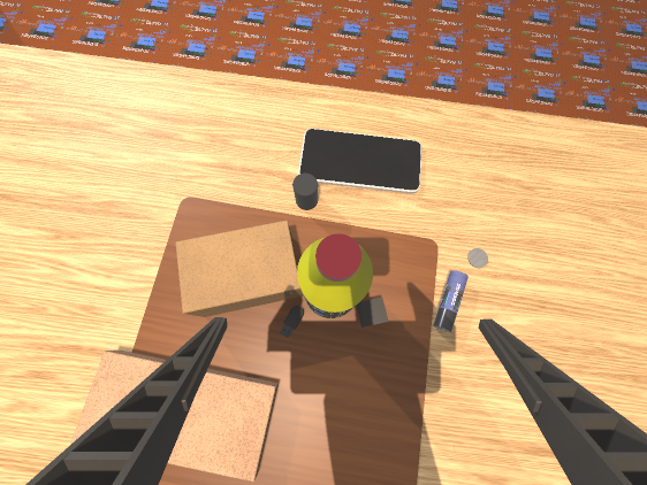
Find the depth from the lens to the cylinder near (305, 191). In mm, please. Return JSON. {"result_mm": 380}
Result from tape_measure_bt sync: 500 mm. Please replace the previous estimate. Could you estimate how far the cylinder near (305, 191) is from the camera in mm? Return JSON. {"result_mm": 500}
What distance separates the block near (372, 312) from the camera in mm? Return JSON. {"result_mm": 472}
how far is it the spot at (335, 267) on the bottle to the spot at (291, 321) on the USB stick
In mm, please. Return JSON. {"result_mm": 245}
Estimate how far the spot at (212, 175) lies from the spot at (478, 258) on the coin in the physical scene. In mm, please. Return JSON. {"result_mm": 471}
